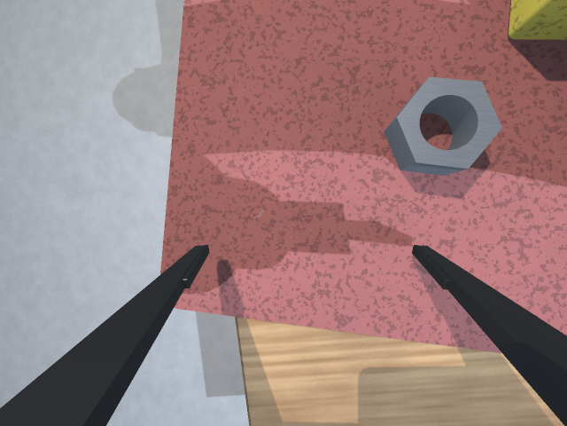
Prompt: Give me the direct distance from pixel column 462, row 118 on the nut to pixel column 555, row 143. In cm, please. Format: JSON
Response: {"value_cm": 5.1}

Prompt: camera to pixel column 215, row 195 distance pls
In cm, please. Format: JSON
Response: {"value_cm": 14.4}

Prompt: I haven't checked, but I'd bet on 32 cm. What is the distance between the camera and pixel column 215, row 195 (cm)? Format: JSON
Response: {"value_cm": 14.4}

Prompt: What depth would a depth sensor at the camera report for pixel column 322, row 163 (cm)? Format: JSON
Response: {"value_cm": 13.8}

